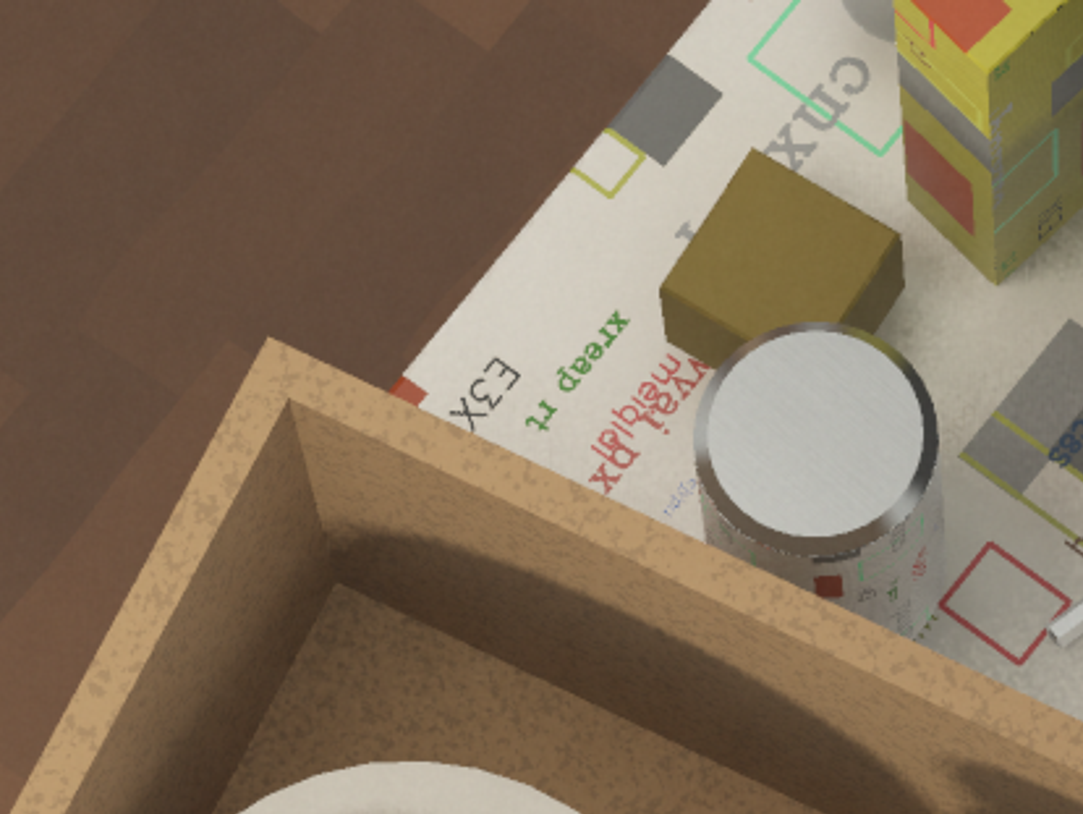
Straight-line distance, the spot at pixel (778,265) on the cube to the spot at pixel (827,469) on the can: 11cm.
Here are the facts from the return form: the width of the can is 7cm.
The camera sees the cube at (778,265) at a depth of 274cm.
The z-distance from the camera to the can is 265cm.
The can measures 7cm across.
